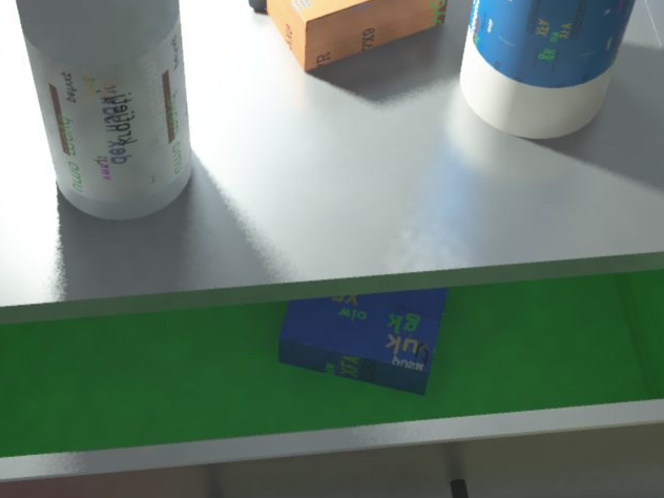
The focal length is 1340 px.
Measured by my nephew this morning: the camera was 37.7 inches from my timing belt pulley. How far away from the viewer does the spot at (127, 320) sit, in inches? 29.8 inches
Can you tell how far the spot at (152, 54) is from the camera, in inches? 22.4 inches
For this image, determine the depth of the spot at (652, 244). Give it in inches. 25.9 inches
